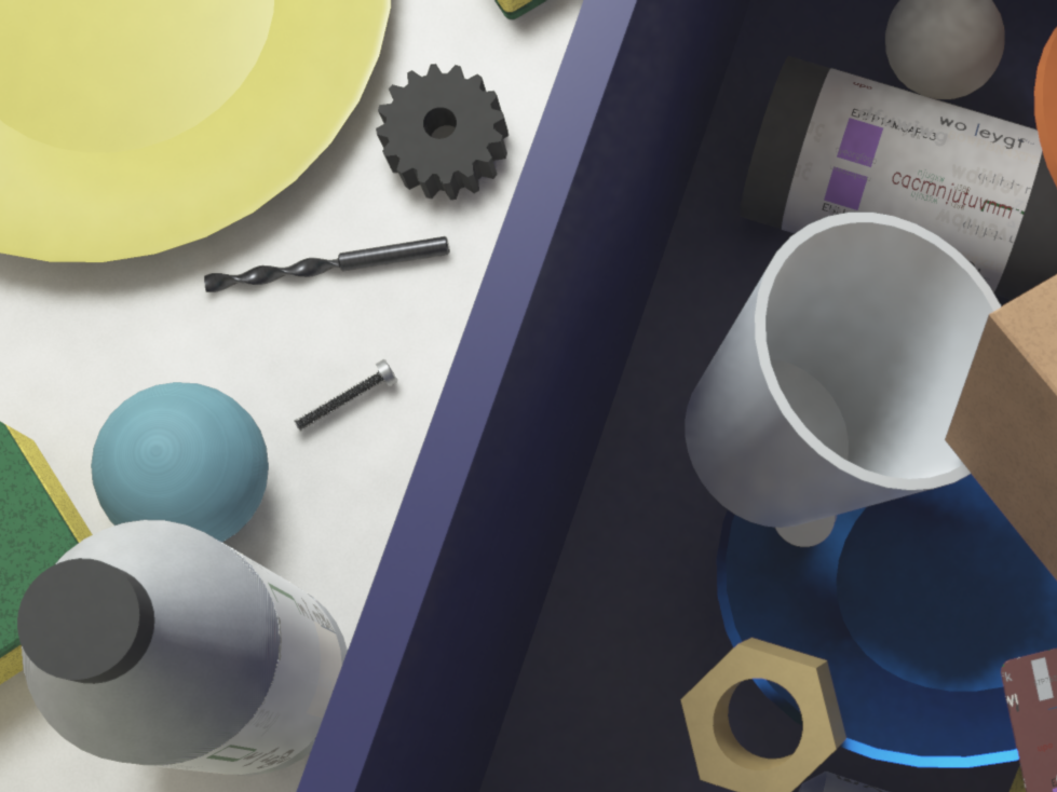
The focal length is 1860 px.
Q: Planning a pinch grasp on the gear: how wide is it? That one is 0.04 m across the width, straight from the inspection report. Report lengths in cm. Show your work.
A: Physical size ≈ 4.0 cm, as given
No estimate is needed, so the answer is 4.0 cm.
